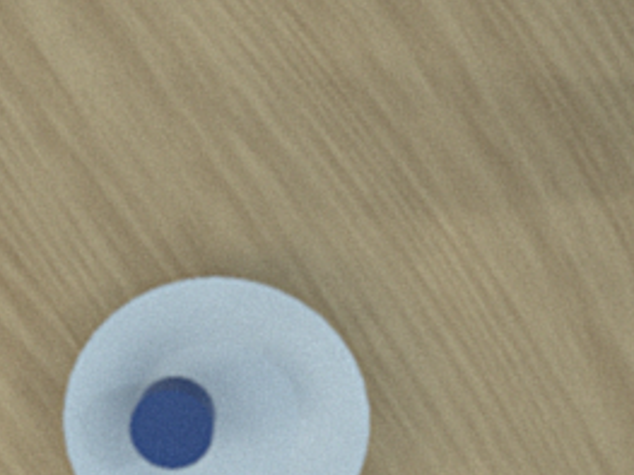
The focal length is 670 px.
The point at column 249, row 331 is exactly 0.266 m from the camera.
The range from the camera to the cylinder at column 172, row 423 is 0.248 m.
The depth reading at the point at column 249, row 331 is 0.266 m.
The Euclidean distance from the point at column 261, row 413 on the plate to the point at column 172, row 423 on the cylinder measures 0.041 m.
